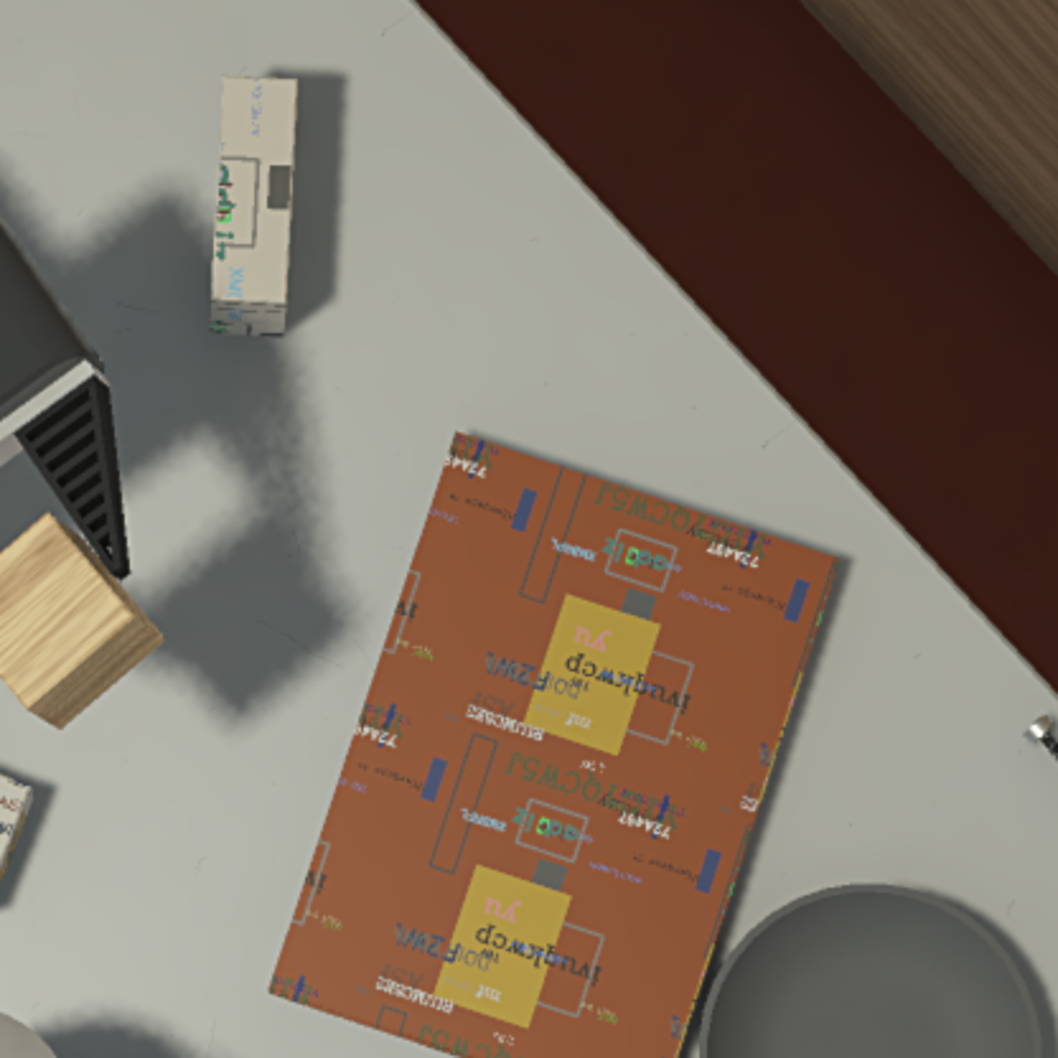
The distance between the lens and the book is 2.46m.
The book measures 0.15m across.
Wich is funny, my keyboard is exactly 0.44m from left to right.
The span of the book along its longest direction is 0.21m.
